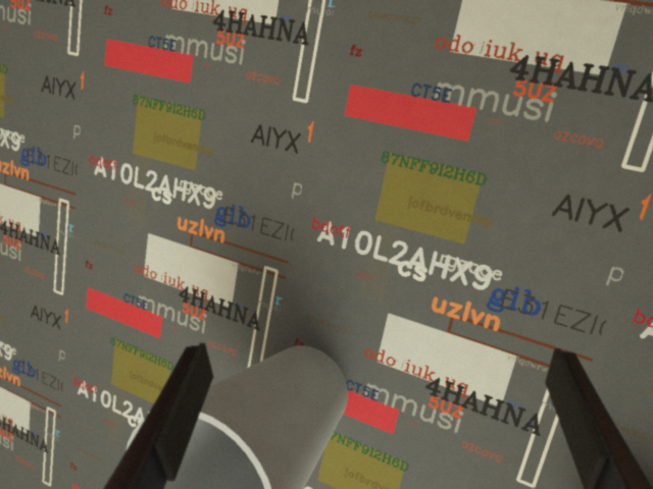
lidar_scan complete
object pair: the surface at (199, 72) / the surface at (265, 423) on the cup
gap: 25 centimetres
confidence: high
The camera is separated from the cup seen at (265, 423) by 25 centimetres.
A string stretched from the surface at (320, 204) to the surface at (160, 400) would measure 22 centimetres.
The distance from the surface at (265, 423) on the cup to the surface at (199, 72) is 25 centimetres.
